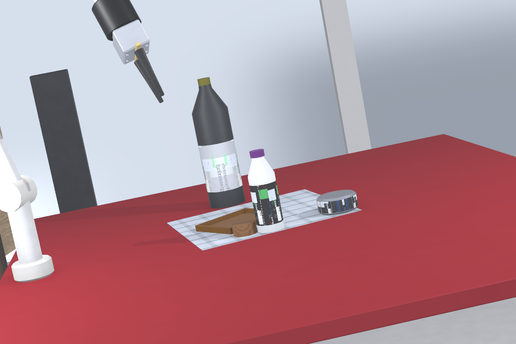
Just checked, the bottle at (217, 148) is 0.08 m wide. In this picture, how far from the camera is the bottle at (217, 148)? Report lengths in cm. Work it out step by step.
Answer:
Actual span = 8.0 cm (as stated)
Opposite edges: (198, 145), (233, 139)
Span in the image = √((233 − 198)² + (145 − 139)²) = 36 px
Focal length ≈ 990 px
Depth = focal length × actual span ÷ span in the image = 990 × 8.0 ÷ 36 = 220.0 cm
